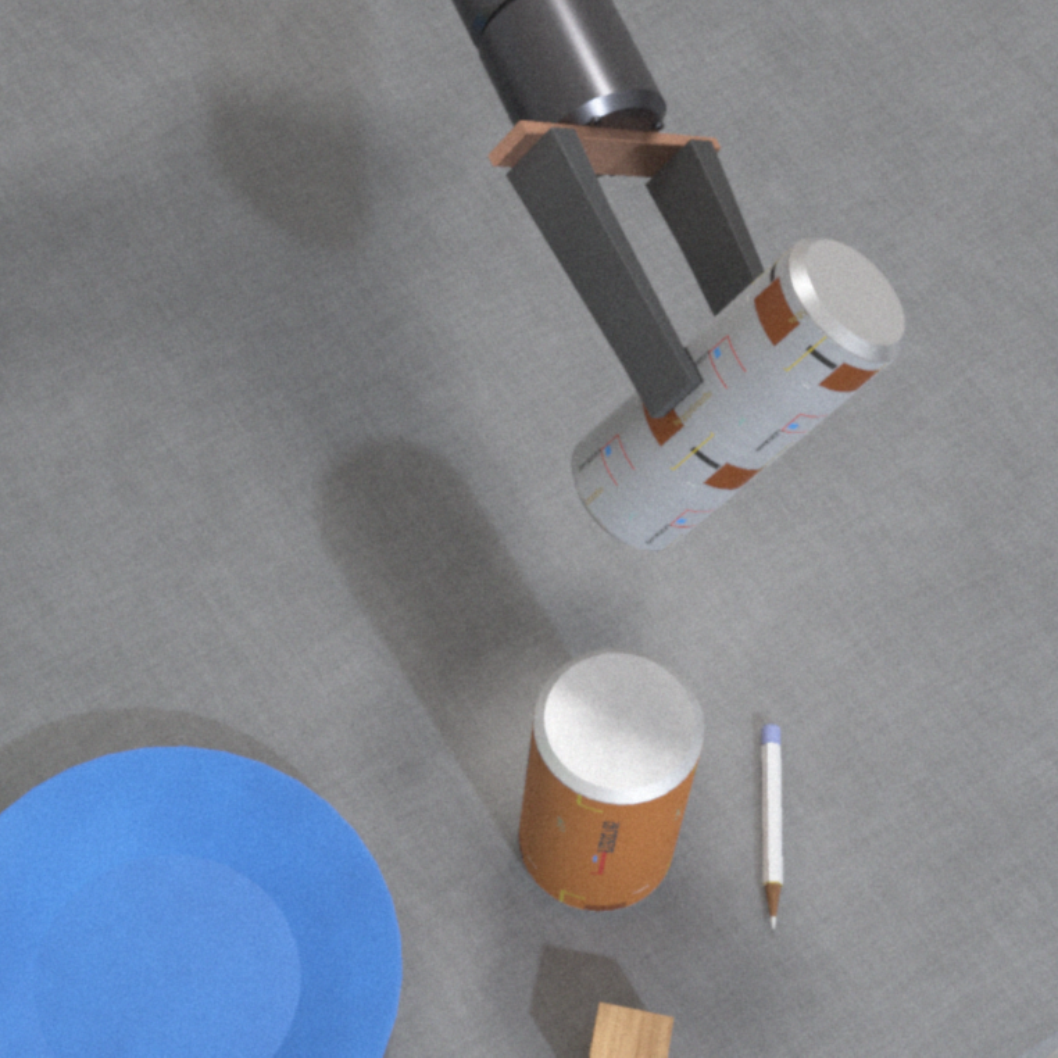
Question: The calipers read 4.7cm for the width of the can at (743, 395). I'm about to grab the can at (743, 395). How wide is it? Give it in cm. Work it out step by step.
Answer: Real size ≈ 4.7 cm (your figure)
There's nothing to calculate: the width is 4.7 cm.
